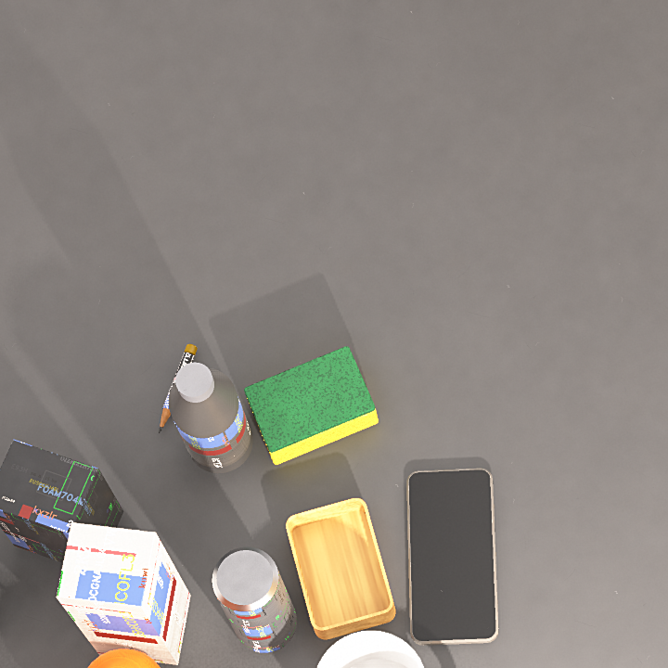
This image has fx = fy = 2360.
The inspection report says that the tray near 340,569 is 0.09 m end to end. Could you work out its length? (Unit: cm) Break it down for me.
Physical size = 9.0 cm, as given
There's nothing to calculate: the length is 9.0 cm.
